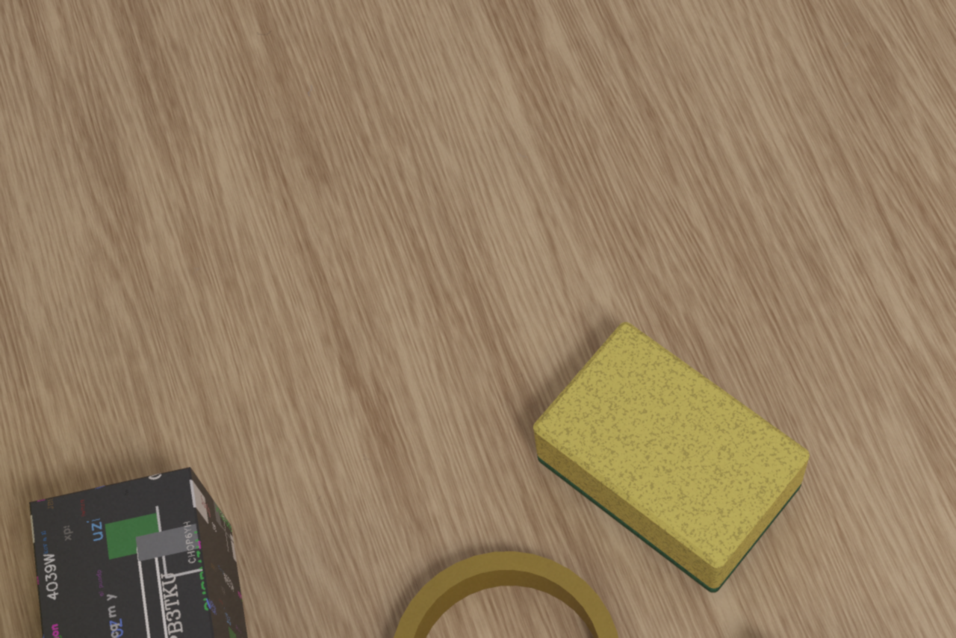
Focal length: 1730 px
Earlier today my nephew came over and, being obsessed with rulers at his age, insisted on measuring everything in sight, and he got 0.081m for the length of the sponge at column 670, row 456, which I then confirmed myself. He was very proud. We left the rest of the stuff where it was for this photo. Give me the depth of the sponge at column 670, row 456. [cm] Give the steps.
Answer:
Real size: about 8.1 cm (as stated)
Edges: (572, 379), (767, 528)
Apparent size = sqrt((767 - 572)^2 + (528 - 379)^2) = 245 px
Distance from the camera = focal length * real size / apparent size = 1730 * 8.1 / 245 = 57.2 cm
